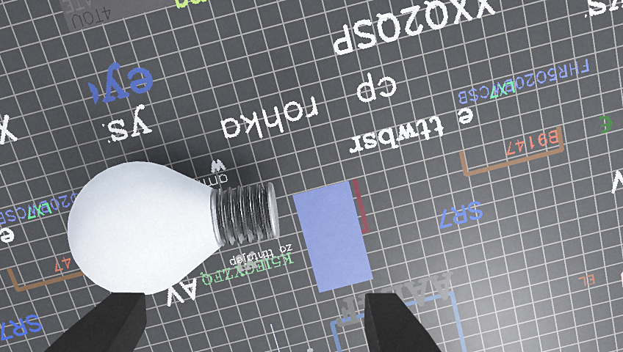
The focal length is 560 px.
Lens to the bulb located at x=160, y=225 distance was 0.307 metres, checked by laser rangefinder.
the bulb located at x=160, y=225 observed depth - 0.307 metres
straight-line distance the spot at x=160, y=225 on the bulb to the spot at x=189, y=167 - 0.075 metres
